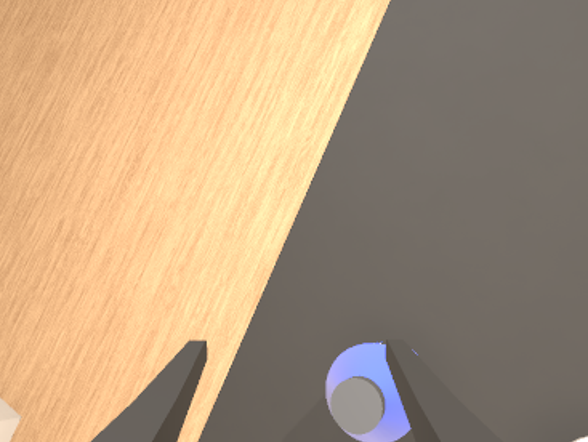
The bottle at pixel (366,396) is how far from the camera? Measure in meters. 0.208m.
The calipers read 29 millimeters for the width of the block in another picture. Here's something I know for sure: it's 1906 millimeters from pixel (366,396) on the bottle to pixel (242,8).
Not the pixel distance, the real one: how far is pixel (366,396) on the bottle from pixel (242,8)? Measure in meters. 1.906m.
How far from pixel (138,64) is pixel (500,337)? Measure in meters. 2.038m.
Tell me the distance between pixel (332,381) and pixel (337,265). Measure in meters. 0.178m.
